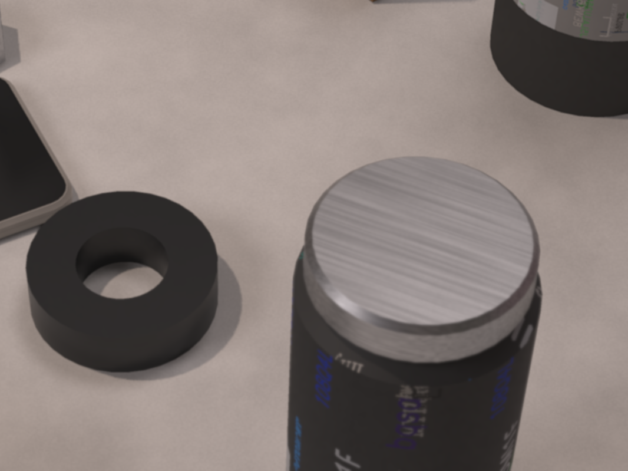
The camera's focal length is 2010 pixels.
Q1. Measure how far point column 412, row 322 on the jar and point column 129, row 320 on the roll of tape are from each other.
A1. 0.189 m.

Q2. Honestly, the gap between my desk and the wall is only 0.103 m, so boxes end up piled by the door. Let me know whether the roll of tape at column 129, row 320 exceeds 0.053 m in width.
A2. Yes.

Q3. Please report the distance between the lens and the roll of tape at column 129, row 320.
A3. 0.674 m.

